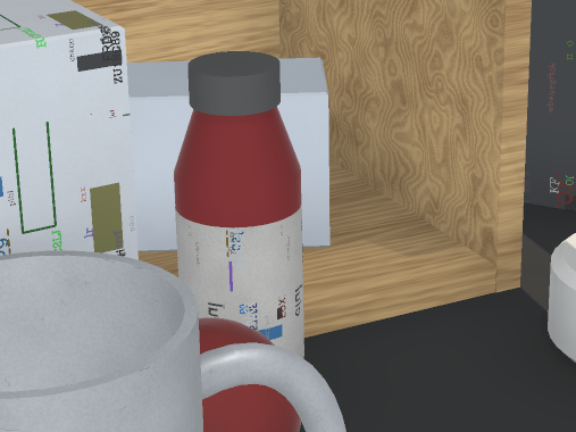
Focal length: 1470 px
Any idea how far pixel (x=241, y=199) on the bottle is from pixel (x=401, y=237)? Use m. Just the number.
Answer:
0.162
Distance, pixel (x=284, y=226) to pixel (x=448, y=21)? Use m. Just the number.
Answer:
0.15
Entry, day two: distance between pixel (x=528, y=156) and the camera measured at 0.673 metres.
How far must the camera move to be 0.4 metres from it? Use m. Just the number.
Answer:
0.273
